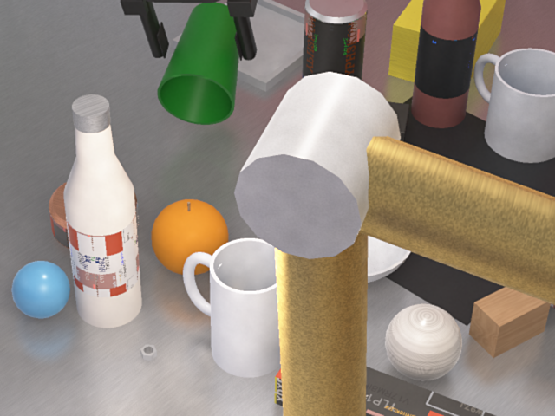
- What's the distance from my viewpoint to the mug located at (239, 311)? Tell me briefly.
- 1.084 m.
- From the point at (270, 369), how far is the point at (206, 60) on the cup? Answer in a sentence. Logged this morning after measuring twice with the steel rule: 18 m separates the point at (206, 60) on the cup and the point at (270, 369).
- That 18 m doesn't fit this picture. I'd estimate 0.35 m.
